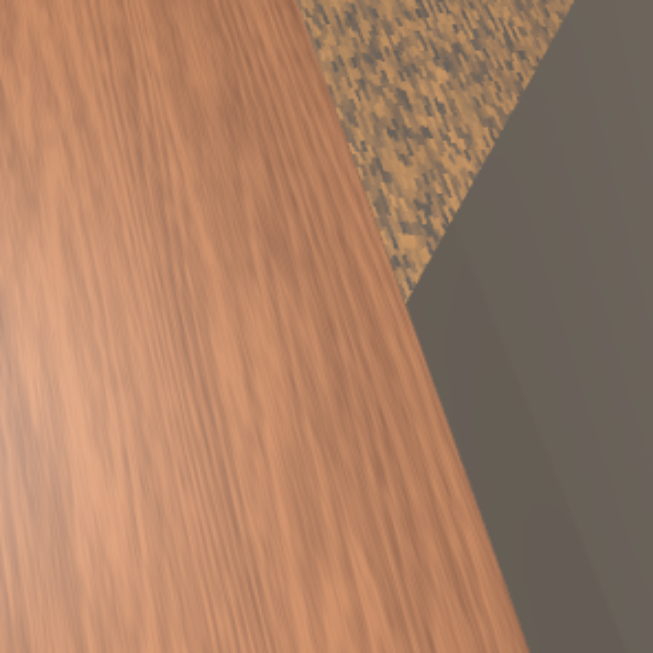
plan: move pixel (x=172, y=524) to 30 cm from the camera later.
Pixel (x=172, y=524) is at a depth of 40.5 cm.
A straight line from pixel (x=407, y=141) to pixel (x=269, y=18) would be 110 cm long.
